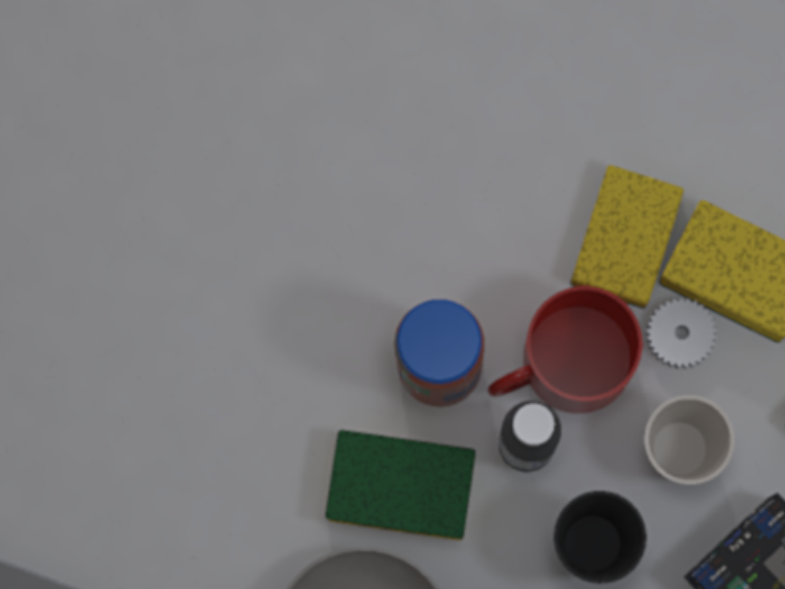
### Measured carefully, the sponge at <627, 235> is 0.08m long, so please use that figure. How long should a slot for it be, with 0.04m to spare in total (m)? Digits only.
0.12

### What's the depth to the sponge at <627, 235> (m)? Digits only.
1.4

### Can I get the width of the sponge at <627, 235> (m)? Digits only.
0.05

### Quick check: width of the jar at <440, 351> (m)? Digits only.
0.05

